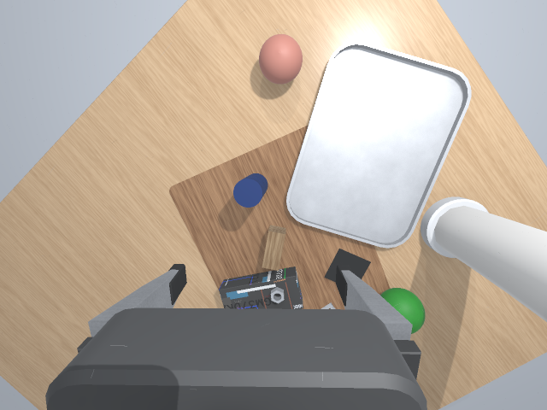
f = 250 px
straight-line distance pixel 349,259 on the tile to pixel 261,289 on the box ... 14.9 cm
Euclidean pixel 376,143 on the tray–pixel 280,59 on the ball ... 17.5 cm
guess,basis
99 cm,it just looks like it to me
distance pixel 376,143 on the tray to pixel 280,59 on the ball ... 17.5 cm
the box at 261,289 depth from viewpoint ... 39.3 cm
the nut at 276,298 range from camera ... 38.9 cm
